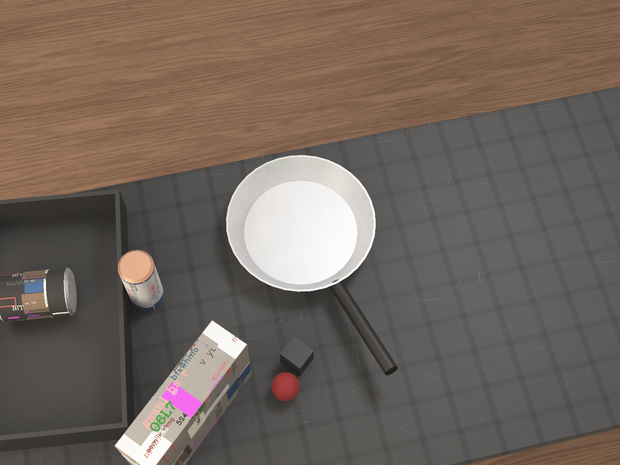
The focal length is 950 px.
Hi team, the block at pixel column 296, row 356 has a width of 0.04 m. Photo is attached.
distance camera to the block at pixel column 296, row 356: 1.29 m.
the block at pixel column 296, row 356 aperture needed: 0.04 m.
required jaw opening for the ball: 0.04 m.
